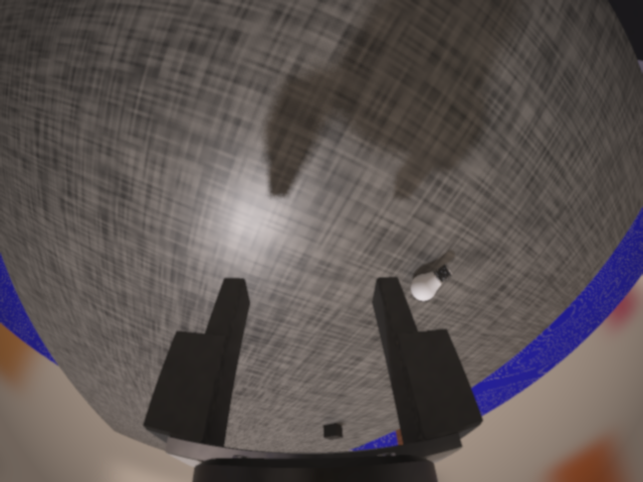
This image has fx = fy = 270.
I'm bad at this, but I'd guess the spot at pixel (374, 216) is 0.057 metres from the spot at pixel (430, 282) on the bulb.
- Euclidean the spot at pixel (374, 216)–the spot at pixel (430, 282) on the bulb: 0.068 metres
